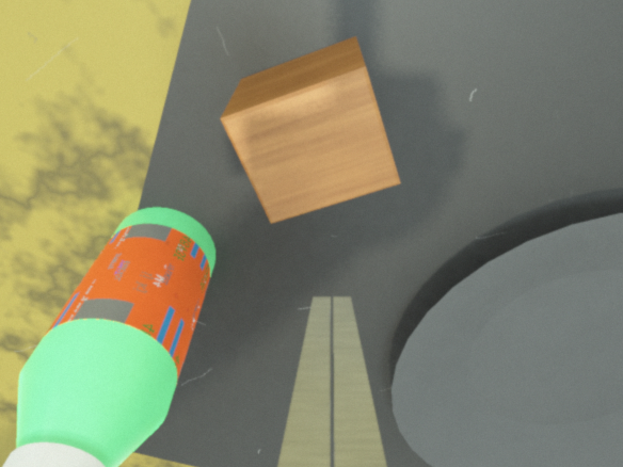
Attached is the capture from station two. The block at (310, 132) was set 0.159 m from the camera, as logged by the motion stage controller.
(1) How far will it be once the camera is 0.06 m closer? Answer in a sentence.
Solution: It works out to 0.099 m.
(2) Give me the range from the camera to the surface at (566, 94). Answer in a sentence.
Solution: It's 0.201 m away.
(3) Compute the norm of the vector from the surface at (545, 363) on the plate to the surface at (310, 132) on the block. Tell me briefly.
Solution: Straight line: 0.218 m.
